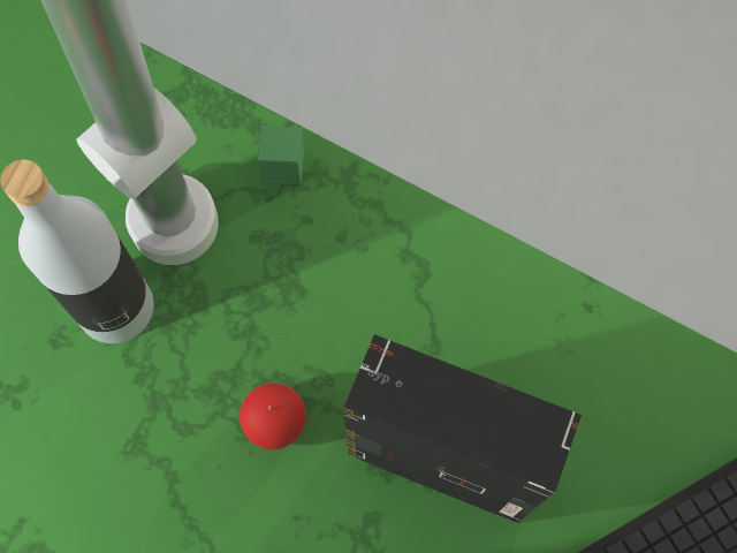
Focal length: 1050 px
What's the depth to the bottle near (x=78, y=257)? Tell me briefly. 83.8 cm from the camera.
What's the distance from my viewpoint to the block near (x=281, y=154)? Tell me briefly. Close to 103.4 cm.
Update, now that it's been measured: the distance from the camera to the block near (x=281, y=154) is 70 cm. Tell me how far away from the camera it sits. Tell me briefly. It's 70 cm away.
